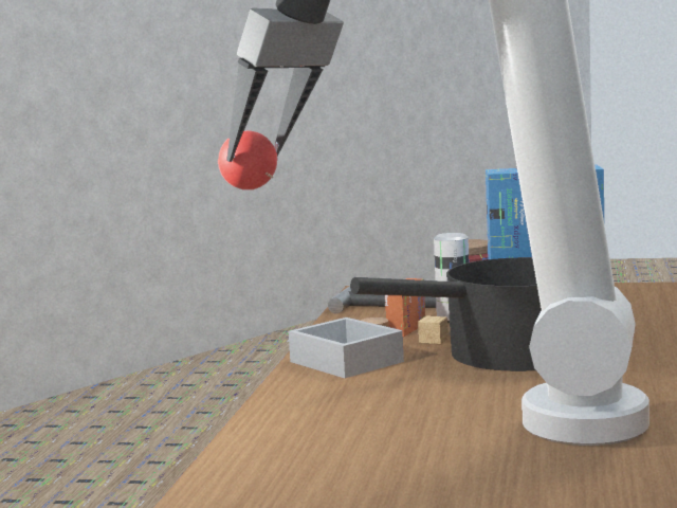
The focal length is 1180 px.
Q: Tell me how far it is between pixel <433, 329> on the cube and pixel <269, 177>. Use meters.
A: ~0.44 metres
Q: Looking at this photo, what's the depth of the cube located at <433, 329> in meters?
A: ~1.71 metres
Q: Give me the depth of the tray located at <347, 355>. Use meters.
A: ~1.57 metres
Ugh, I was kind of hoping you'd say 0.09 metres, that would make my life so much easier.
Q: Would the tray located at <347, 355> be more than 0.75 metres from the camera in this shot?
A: yes
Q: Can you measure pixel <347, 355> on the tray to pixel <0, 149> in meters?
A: ~2.76 metres
